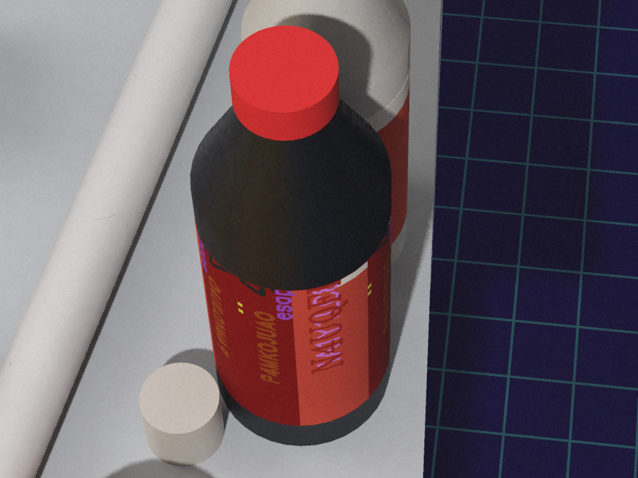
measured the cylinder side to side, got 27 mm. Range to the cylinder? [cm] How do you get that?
Physical span = 2.7 cm (given)
Opposite edges: (142, 422), (221, 406)
Span in pixels = √((221 − 142)² + (422 − 406)²) = 81 px
Focal length ≈ 2010 px
Distance = focal length × physical span ÷ span in pixels = 2010 × 2.7 ÷ 81 = 67.0 cm
